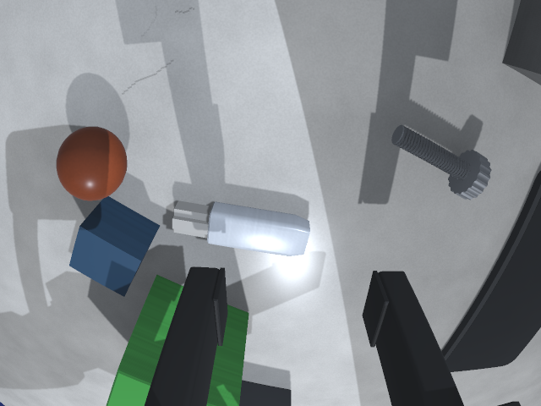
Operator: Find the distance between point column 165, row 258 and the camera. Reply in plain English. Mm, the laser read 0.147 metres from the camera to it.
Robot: It's 0.147 metres.
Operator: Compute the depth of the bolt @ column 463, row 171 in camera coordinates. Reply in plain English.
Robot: The depth is 0.108 metres.
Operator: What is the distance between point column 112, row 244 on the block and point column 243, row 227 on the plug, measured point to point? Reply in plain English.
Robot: Straight line: 0.049 metres.
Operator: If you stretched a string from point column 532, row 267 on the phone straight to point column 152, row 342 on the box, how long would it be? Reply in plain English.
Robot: Straight line: 0.182 metres.
